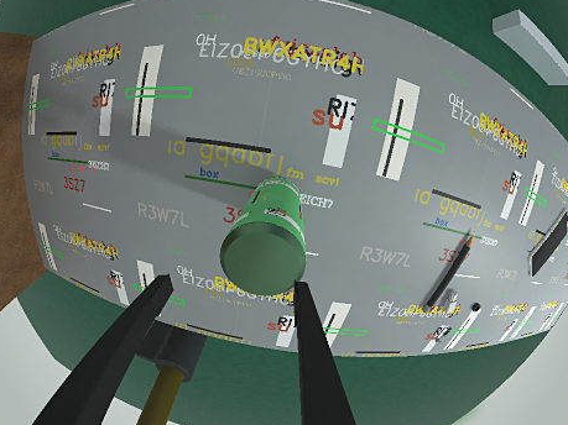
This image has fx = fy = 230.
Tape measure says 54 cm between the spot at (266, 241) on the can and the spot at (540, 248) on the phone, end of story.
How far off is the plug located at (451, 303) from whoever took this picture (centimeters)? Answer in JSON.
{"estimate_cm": 29.2}
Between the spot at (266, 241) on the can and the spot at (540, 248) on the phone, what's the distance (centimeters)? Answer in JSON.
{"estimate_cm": 54}
